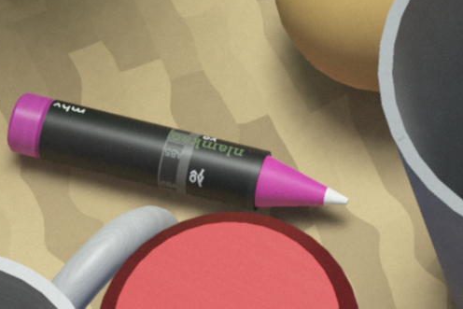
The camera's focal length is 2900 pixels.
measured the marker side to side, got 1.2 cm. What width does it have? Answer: 1.2 cm
